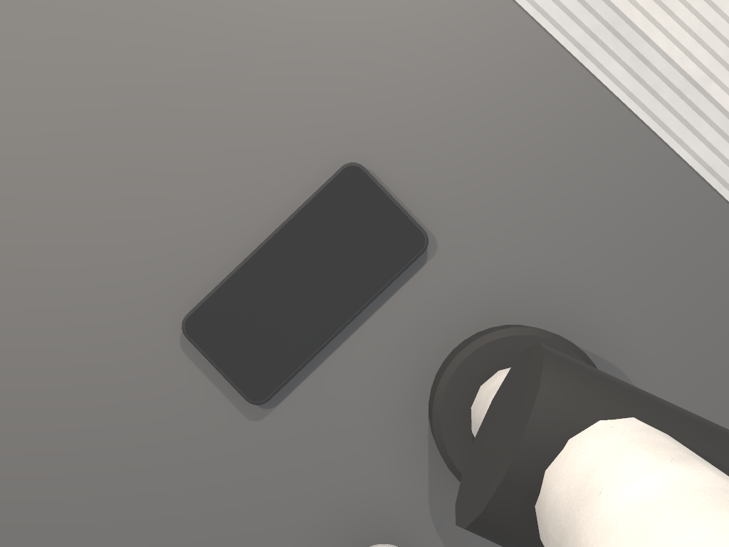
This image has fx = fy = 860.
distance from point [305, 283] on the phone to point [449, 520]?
162 mm.
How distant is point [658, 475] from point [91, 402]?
365 mm.
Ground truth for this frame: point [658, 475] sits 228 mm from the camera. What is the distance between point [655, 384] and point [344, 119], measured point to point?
240 mm.
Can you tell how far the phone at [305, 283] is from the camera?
497 mm.
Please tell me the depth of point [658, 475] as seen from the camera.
228 mm.
